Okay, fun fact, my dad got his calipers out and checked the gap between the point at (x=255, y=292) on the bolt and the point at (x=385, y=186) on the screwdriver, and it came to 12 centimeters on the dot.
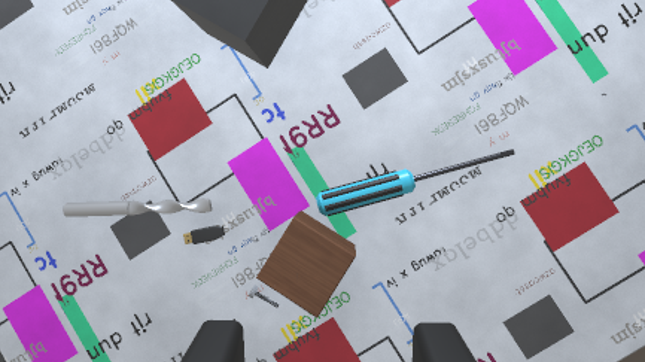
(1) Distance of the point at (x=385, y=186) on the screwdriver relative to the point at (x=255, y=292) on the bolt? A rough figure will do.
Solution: Straight line: 12 centimeters.
